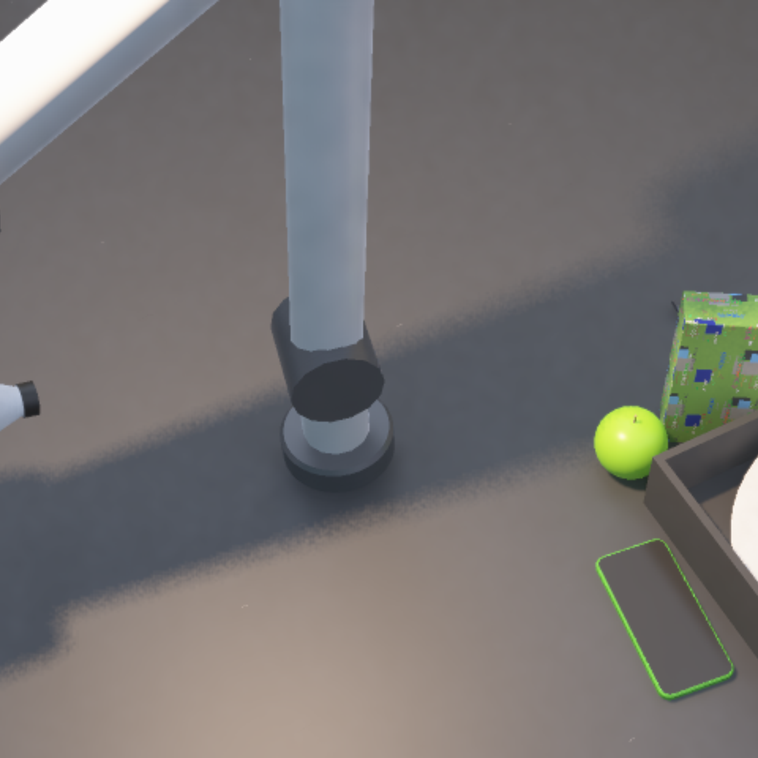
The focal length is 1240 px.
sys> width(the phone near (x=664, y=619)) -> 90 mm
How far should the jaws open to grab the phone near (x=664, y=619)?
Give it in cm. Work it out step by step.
Physical size ≈ 9.0 cm (from the question)
So the width is 9.0 cm.
